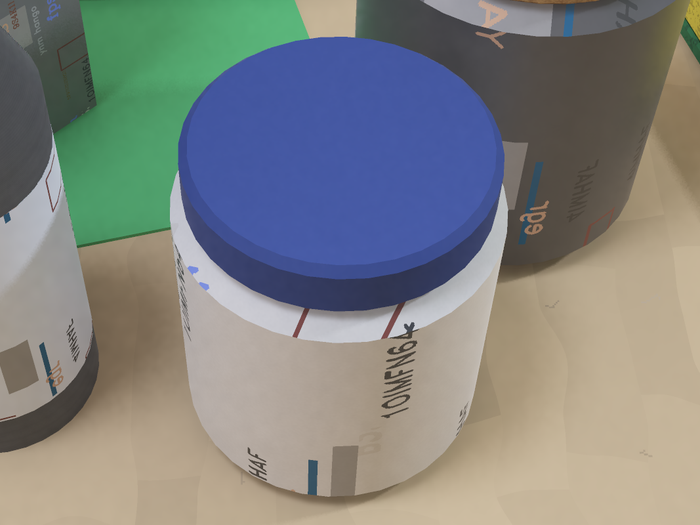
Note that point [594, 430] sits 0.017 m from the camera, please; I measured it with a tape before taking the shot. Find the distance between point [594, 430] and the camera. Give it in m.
0.017 m can't be right. It looks like about 0.348 m.
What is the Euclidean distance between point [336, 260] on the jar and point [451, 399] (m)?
Around 0.068 m
